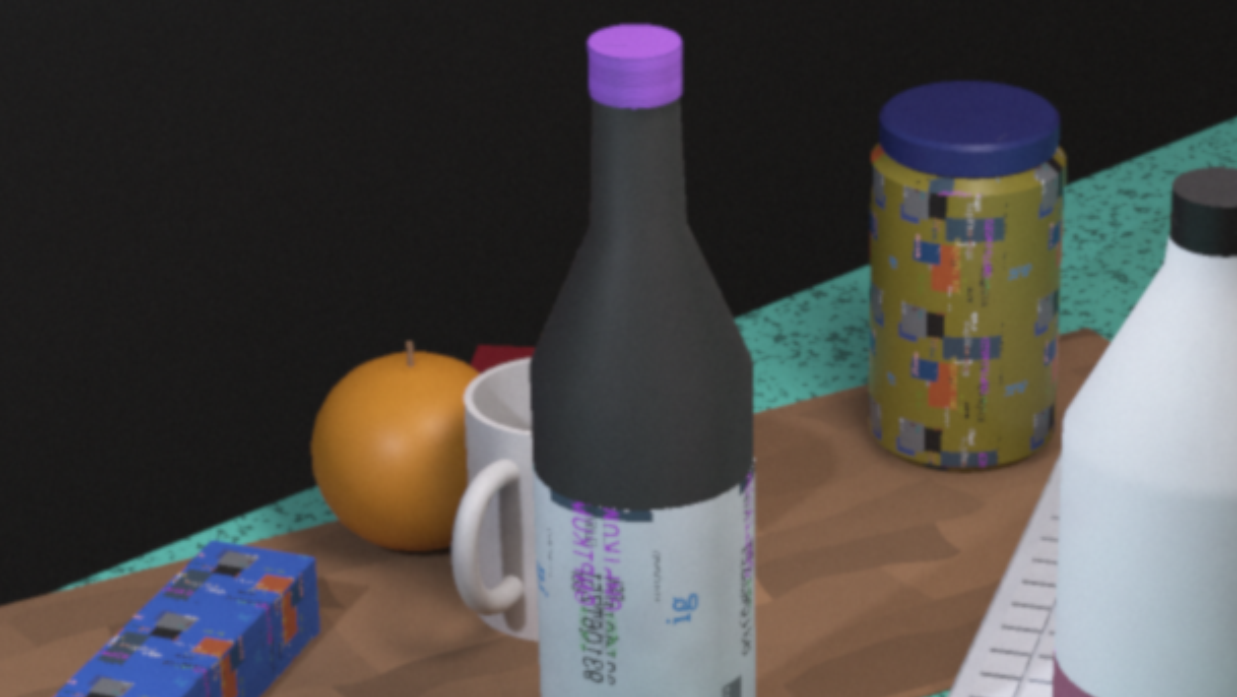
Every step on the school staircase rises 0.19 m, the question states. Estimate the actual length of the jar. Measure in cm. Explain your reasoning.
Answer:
Depth ≈ 166.0 cm
Edge pixels: (962, 472), (970, 82)
Size in the image = √((970 - 962)² + (472 - 82)²) = 390 px
Focal length ≈ 3950 px
Actual size = depth × size in the image / focal length = 166.0 × 390 / 3950 = 16.4 cm
